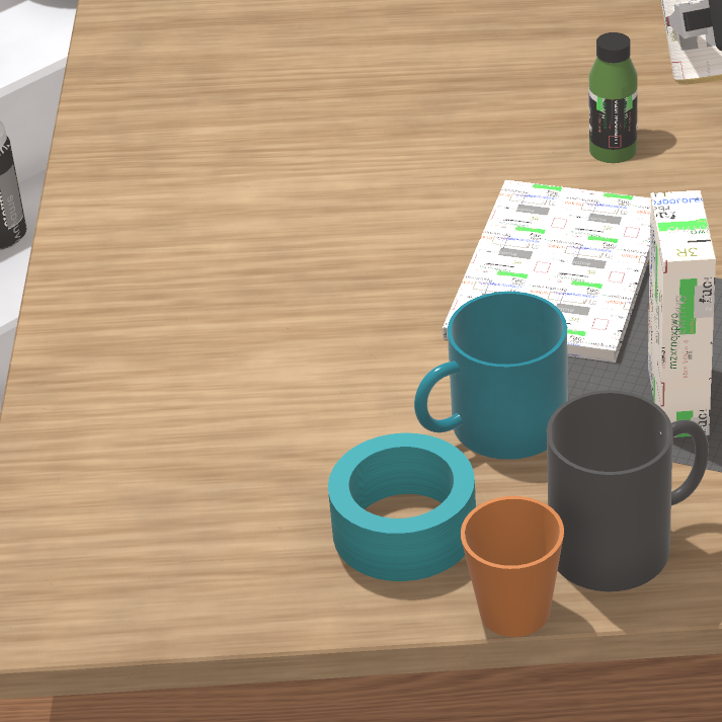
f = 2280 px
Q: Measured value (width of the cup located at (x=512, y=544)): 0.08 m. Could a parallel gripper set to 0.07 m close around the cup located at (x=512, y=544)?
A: No.
